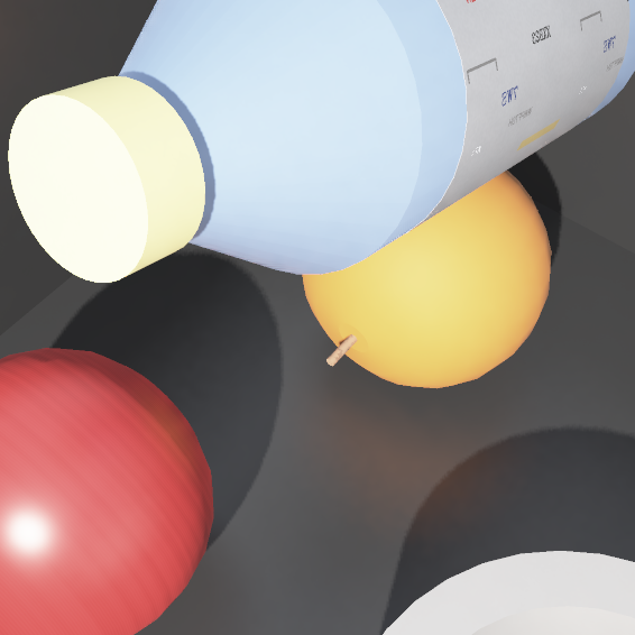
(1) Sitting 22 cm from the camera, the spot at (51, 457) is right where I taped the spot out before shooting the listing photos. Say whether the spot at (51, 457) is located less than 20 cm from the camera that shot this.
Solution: No
